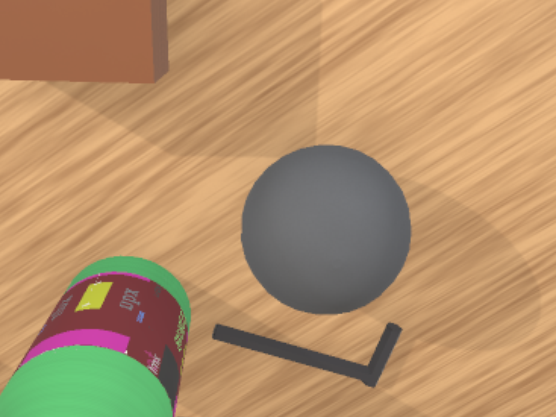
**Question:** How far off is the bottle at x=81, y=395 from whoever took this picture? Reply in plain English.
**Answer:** It's about 156 mm away.

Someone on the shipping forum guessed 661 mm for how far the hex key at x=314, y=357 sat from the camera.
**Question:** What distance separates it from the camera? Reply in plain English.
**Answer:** Approximately 245 mm.

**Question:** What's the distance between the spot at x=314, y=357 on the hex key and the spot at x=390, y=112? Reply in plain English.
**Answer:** The distance is about 101 mm.

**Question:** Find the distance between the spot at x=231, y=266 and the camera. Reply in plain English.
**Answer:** Looks like 237 mm.

